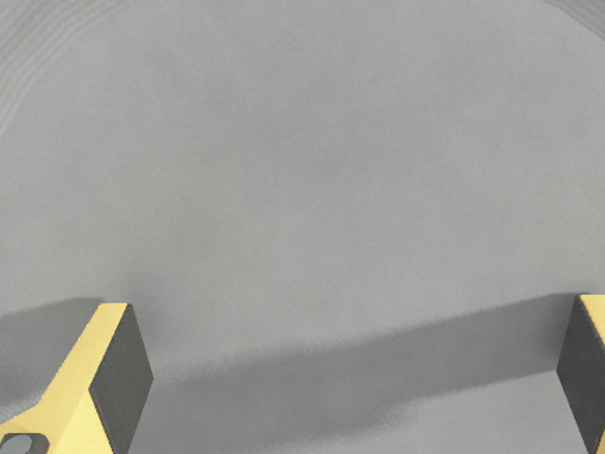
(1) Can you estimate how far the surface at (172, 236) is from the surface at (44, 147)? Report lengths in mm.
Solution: 29
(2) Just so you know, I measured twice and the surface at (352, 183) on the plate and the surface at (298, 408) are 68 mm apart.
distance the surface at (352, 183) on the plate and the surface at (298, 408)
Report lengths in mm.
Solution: 68
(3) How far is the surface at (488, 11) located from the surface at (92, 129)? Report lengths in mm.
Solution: 72
